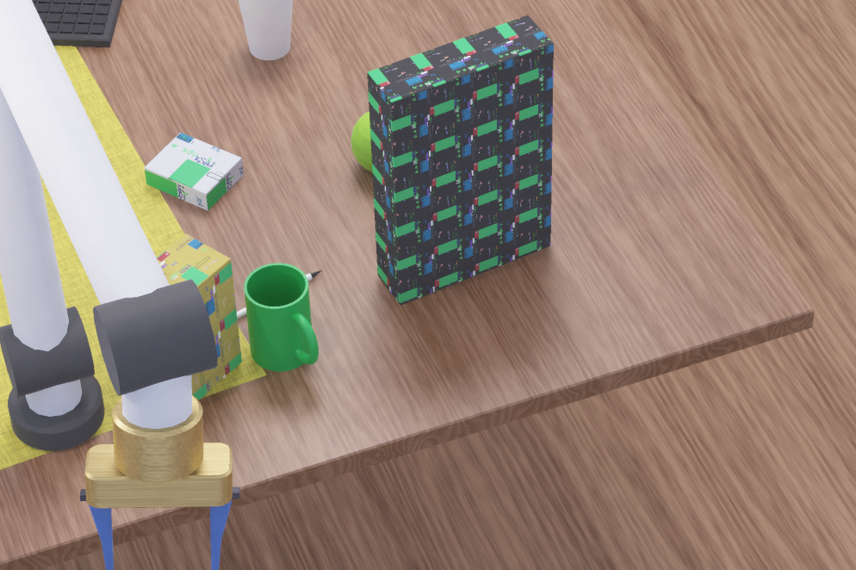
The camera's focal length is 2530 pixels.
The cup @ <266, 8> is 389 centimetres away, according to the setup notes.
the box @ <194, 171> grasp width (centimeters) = 12
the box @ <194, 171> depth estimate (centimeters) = 374
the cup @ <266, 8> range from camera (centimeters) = 389
